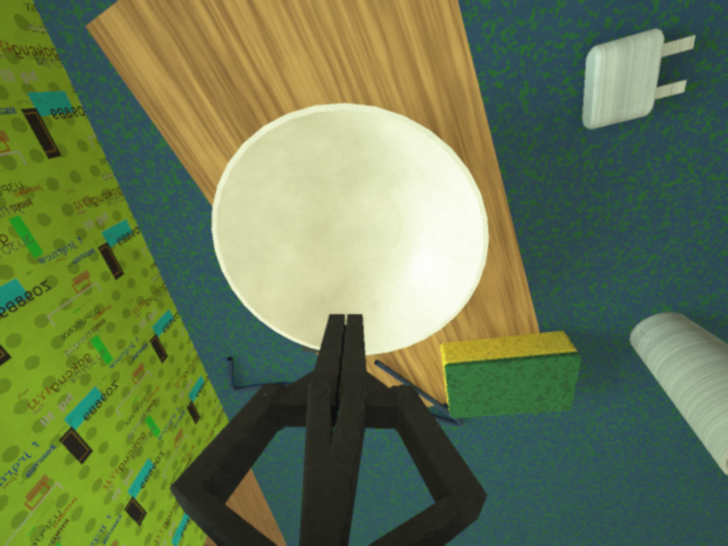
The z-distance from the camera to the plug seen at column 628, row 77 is 7.3 in.
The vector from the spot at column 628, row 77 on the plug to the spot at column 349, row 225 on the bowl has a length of 7.6 in.
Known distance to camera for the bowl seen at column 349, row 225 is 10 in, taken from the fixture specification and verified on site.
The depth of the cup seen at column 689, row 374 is 9.2 in.
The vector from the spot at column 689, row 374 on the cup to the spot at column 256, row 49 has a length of 14.6 in.
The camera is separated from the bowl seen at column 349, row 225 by 10 in.
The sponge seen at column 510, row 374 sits 11.2 in from the camera.
